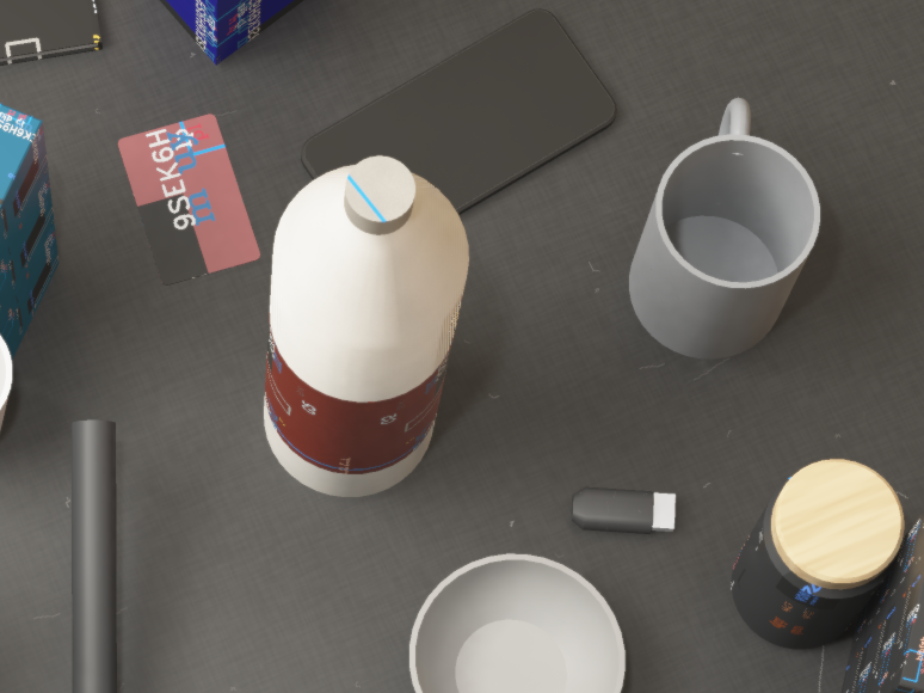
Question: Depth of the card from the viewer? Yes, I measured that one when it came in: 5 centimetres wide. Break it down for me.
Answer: Real size = 5.0 cm (given)
Endpoints: (140, 214), (236, 184)
Size in pixels = √((236 - 140)² + (214 - 184)²) = 101 px
Focal length ≈ 3310 px
Distance = focal length · real size / size in pixels = 3310 · 5.0 / 101 = 163.9 cm
